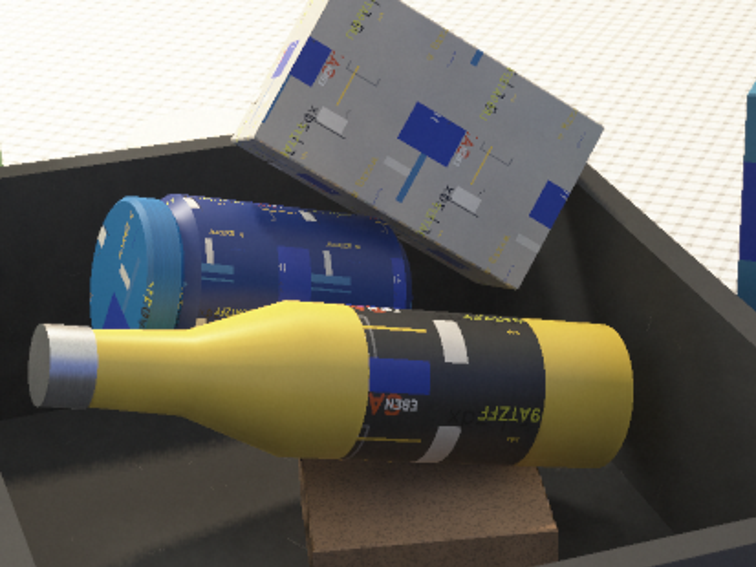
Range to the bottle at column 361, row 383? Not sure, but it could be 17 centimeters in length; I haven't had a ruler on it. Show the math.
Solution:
True span ≈ 23.4 cm
Edge pixels: (30, 362), (631, 400)
Span in the image = √((631 - 30)² + (400 - 362)²) = 602 px
Focal length ≈ 2100 px
Distance from the camera = focal length · true span / span in the image = 2100 · 23.4 / 602 = 81.6 cm
